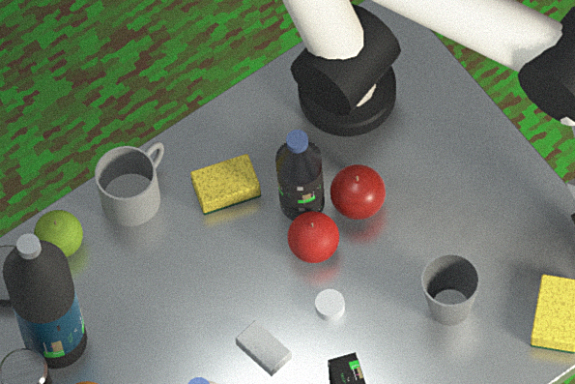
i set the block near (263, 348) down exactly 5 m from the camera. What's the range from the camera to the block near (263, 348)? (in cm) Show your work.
Depth = 500.0 cm (from the question)
Answer: 500.0 cm
